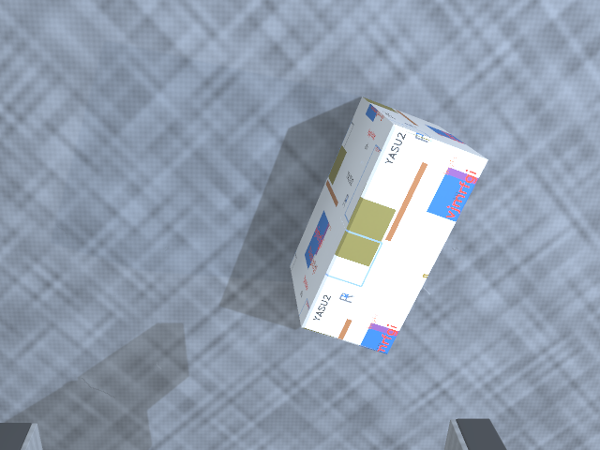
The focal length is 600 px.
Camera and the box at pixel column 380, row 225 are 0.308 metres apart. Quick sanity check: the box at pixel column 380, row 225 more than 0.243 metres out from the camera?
yes

